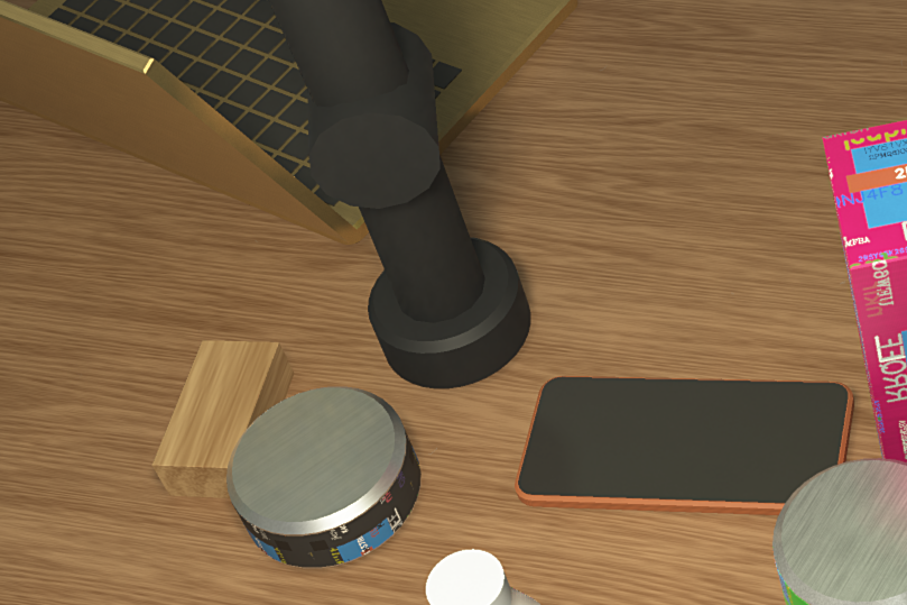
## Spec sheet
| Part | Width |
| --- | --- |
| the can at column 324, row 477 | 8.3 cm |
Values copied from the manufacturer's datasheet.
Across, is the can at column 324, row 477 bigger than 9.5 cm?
no

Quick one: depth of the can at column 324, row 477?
102.6 cm.

